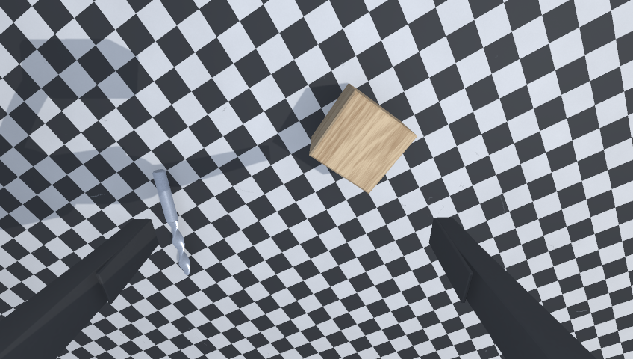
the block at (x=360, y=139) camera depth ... 0.171 metres
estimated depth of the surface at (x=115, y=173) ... 0.235 metres
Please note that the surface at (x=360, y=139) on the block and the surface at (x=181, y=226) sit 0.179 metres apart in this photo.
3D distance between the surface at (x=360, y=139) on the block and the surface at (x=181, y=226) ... 0.179 metres
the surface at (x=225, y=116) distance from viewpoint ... 0.214 metres
